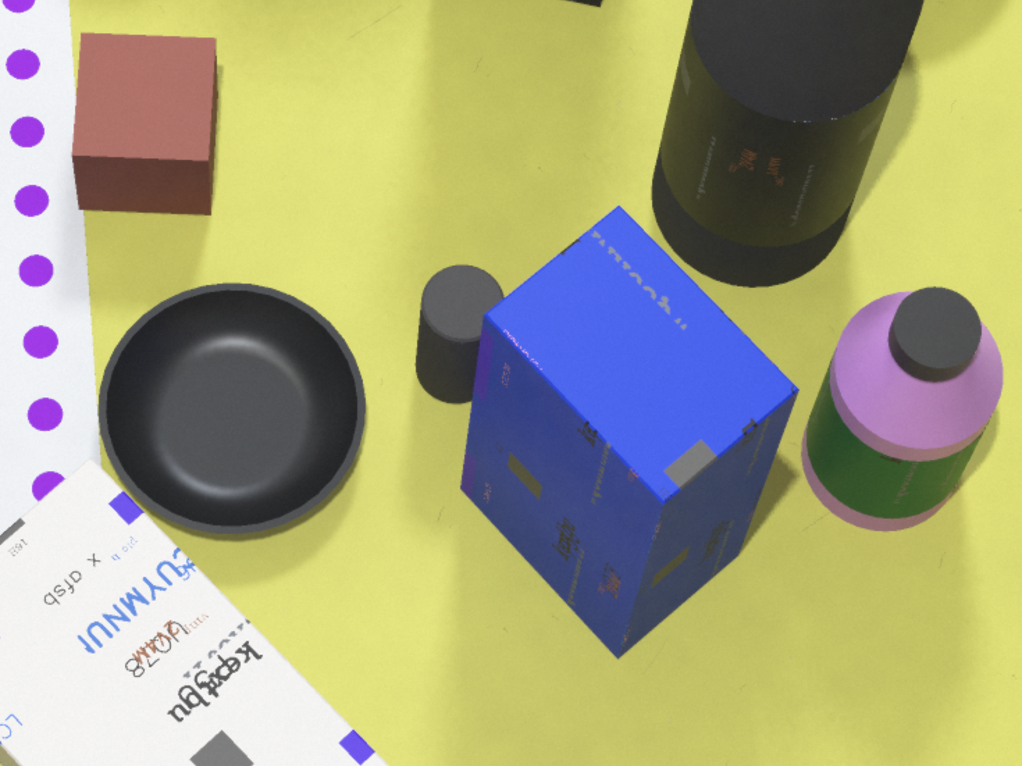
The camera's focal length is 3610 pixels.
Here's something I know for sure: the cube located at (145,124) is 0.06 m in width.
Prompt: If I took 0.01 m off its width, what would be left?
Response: It works out to 0.05 m.

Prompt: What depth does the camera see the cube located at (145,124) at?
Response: In camera coordinates, the cube located at (145,124) has a depth of 1.51 m.

